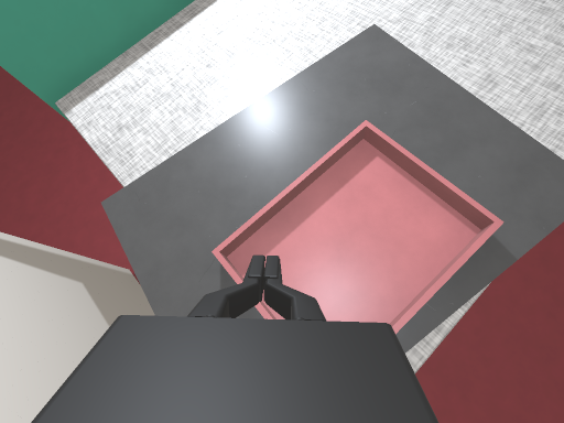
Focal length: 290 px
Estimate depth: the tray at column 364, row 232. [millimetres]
412
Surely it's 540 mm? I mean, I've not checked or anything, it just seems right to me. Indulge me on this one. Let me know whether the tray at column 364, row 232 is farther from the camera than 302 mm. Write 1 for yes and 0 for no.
1
